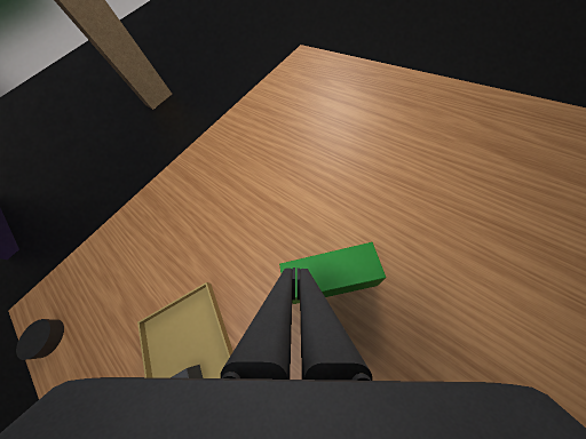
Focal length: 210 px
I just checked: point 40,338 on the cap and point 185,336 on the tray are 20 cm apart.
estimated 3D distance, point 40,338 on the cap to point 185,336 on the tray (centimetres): 20
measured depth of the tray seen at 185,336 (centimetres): 26
